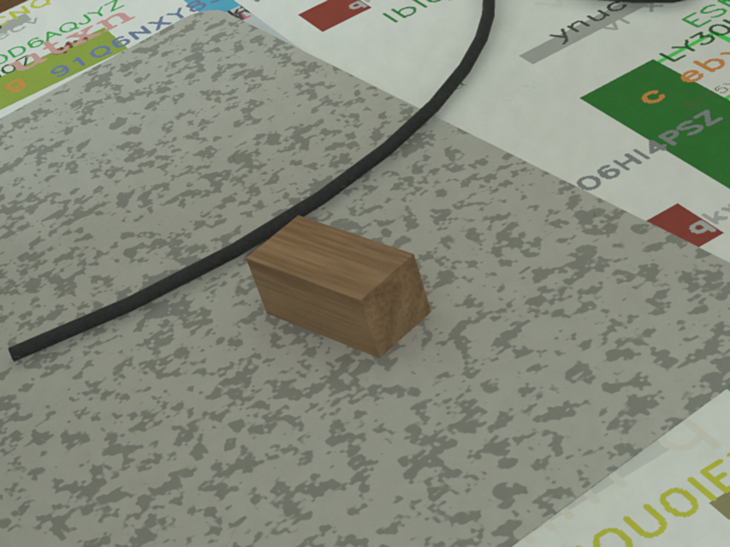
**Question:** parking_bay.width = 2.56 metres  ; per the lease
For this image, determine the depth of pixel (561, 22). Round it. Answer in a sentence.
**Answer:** The distance between the lens and pixel (561, 22) is 0.67 metres.

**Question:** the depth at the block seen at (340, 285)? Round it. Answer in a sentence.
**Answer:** The z-distance from the camera to the block seen at (340, 285) is 0.53 metres.

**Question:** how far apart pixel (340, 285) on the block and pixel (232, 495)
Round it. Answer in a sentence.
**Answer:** Pixel (340, 285) on the block and pixel (232, 495) are 0.07 metres apart.

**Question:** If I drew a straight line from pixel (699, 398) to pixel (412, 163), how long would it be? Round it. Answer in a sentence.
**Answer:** A string stretched from pixel (699, 398) to pixel (412, 163) would measure 0.17 metres.

